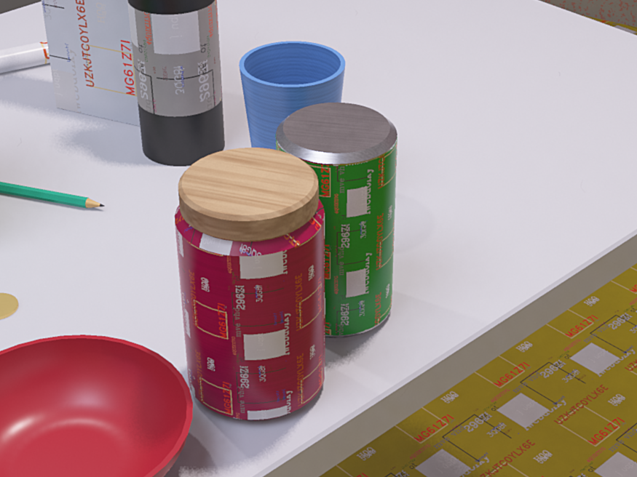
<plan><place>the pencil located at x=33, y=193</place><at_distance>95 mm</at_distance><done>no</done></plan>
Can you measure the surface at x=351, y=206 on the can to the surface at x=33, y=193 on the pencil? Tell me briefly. Looks like 276 mm.
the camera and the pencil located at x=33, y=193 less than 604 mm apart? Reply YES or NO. NO.
